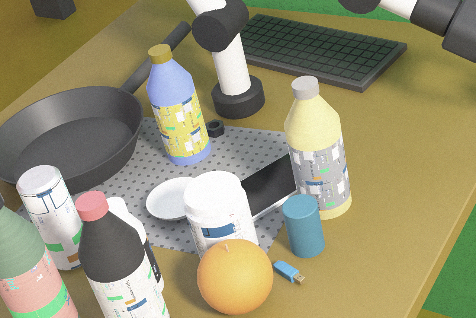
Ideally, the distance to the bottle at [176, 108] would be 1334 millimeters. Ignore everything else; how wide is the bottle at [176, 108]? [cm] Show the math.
Depth ≈ 106.4 cm
Opposite edges: (153, 111), (197, 97)
Span in pixels = √((197 - 153)² + (111 - 97)²) = 46 px
Focal length ≈ 790 px
Physical span = depth × span in pixels / focal length = 106.4 × 46 / 790 = 6.2 cm
